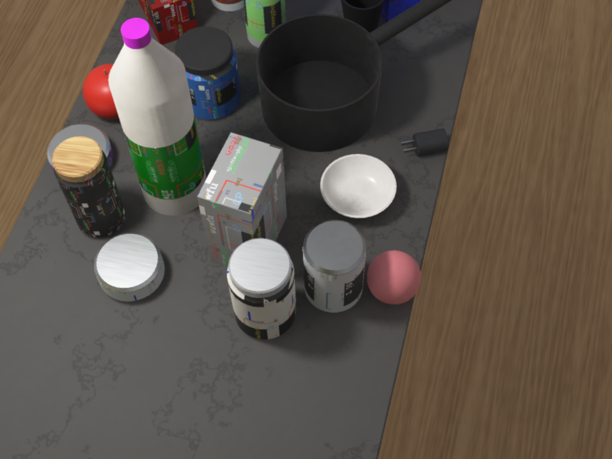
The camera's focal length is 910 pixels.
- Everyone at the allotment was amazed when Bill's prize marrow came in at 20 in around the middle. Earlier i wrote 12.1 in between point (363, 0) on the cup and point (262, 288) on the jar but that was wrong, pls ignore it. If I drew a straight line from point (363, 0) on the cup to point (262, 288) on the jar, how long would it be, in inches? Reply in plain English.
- About 21.6 in.
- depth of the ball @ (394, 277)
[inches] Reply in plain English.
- Somewhere near 42.7 in.
